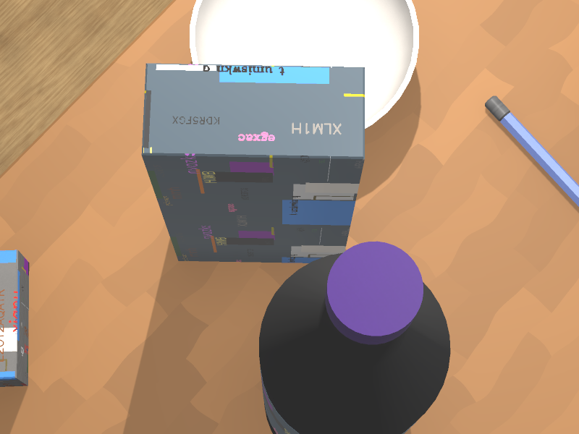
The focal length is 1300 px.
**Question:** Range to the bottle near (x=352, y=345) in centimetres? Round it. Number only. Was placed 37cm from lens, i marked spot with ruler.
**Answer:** 37

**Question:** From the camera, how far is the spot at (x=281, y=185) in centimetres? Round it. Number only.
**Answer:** 49

